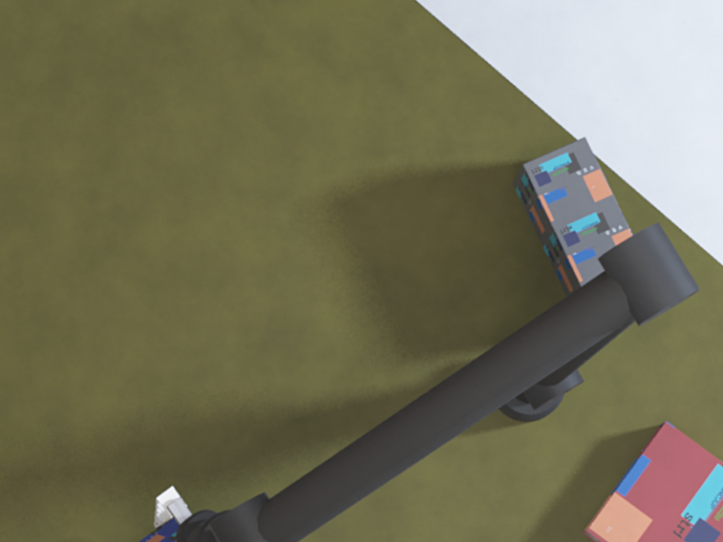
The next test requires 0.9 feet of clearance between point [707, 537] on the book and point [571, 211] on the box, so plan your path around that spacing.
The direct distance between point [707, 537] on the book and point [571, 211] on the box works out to 1.1 feet.
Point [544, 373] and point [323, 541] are 1.8 feet apart.
